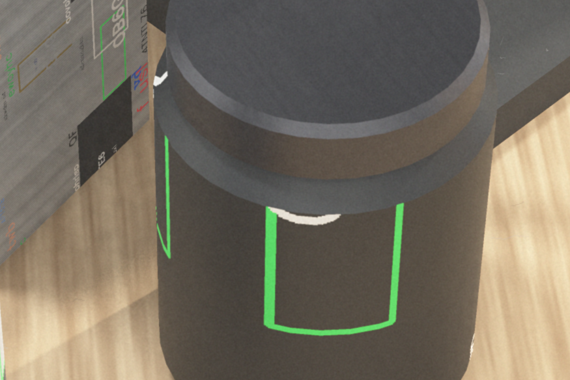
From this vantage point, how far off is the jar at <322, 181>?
534mm

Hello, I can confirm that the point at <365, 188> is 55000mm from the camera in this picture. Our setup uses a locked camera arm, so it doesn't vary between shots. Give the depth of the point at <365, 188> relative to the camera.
About 535mm, going by the photo. Is 55000mm a typo?

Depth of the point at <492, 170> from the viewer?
654mm

